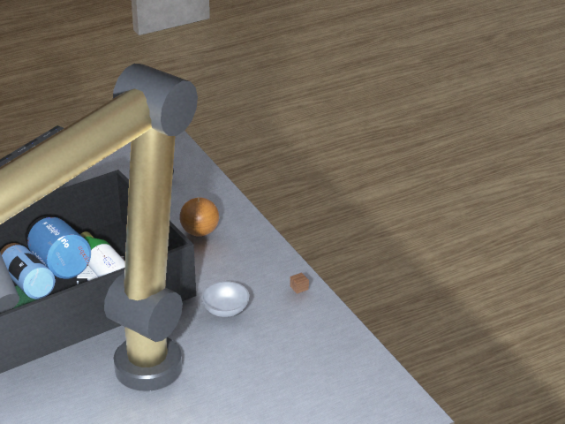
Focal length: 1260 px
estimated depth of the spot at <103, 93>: 4.6 metres
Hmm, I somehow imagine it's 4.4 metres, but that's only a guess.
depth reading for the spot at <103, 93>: 4.6 metres
